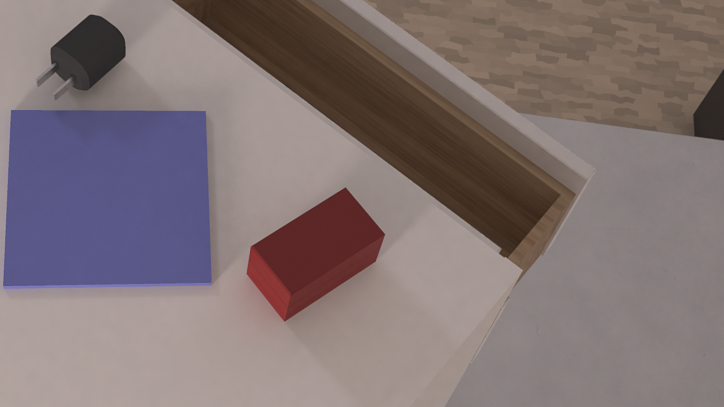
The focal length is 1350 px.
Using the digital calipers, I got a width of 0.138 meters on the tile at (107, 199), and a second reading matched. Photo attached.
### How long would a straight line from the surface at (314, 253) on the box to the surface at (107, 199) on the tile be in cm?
15.6 cm

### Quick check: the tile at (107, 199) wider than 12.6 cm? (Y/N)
Y

